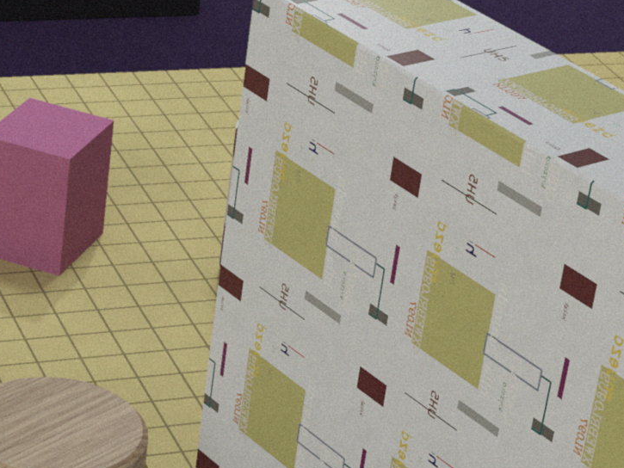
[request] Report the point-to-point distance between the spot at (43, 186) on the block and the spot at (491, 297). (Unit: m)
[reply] They're about 0.472 metres apart.
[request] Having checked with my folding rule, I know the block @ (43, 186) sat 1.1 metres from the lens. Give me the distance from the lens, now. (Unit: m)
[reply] It's 1.1 metres.
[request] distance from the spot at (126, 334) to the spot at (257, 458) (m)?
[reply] 0.327 metres
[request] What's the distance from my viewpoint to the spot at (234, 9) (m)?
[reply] That's 3.906 metres.
